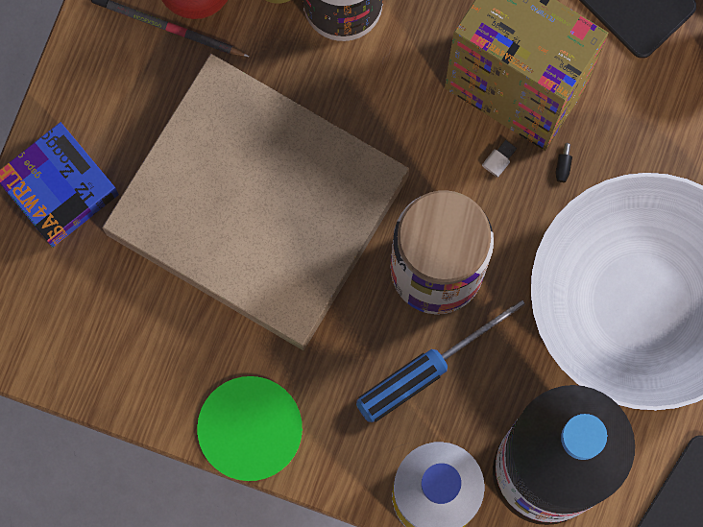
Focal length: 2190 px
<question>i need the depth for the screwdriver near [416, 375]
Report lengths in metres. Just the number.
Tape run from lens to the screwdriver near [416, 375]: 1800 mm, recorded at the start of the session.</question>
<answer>1.8</answer>
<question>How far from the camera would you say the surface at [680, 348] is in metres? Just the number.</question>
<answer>1.82</answer>
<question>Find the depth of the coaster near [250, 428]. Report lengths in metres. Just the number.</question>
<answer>1.81</answer>
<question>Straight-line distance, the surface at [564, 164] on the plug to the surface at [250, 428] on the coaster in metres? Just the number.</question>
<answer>0.34</answer>
